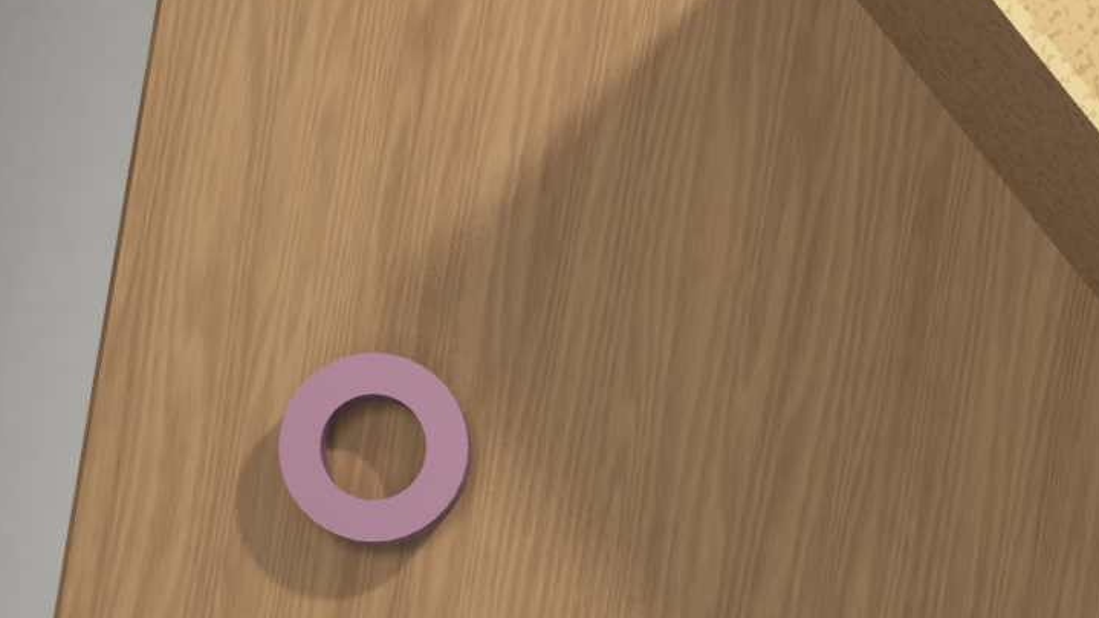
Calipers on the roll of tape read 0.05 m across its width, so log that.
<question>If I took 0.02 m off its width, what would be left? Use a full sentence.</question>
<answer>It works out to 0.03 m.</answer>
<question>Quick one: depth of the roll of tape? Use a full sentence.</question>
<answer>Relative to the camera, the roll of tape sits at a depth of 0.97 m.</answer>
